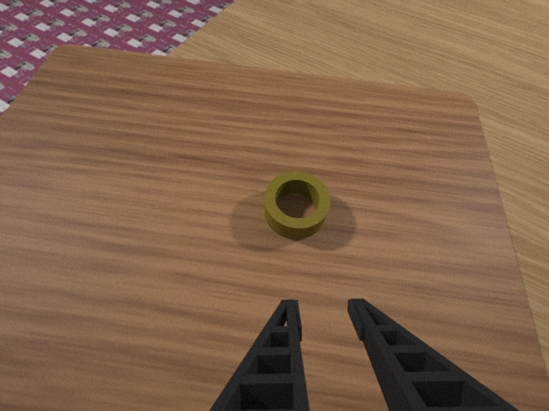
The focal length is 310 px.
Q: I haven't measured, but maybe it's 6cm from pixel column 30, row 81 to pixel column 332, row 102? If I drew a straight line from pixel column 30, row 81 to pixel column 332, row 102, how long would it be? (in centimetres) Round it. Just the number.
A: 29
